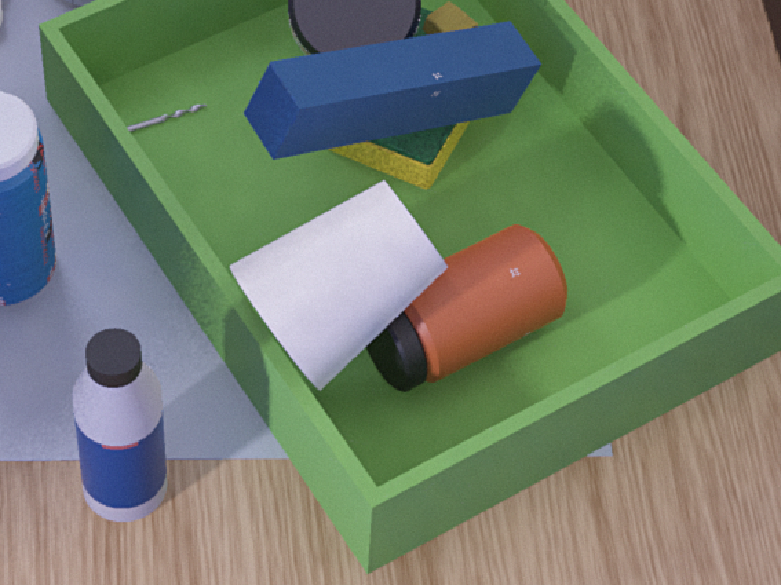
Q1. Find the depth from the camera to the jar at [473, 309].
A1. 4.6 ft

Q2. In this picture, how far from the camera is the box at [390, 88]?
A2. 4.7 ft

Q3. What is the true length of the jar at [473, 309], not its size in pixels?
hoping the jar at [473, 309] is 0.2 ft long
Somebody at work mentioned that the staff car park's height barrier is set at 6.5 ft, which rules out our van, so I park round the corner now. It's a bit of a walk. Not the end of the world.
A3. 0.4 ft

